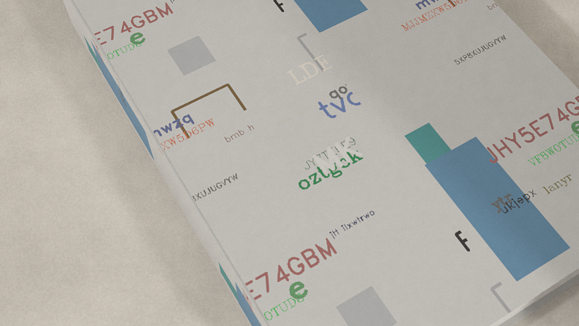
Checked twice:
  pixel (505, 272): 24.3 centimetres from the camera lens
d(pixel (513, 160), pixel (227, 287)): 11.4 centimetres
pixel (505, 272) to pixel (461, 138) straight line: 5.2 centimetres
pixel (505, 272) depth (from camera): 24.3 centimetres
